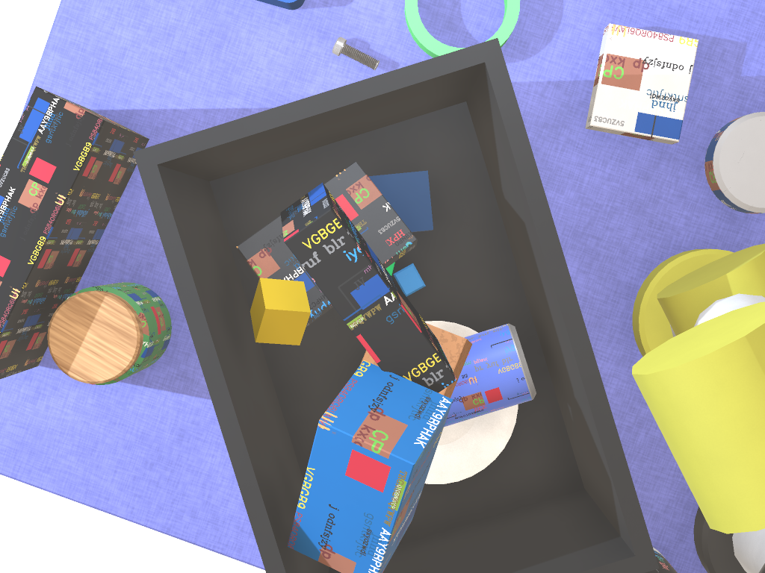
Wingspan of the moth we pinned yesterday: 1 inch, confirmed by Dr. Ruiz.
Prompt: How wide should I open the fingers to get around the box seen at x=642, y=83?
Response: approx. 3.1 inches

